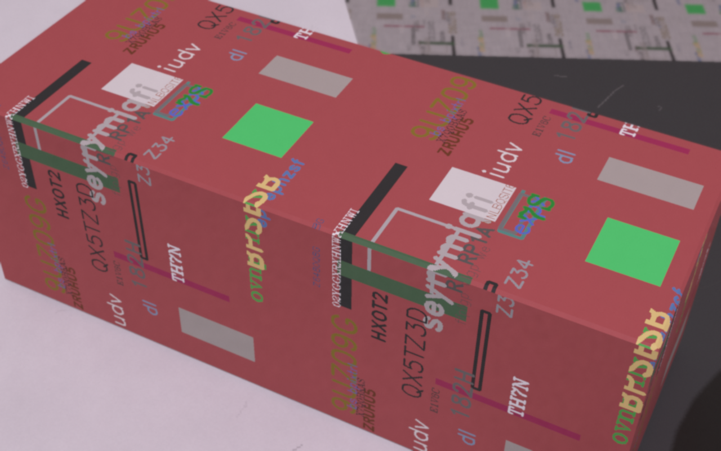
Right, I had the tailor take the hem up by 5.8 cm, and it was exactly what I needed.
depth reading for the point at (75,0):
46 cm.
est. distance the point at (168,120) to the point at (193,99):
1.1 cm.
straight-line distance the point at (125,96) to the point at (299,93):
4.6 cm.
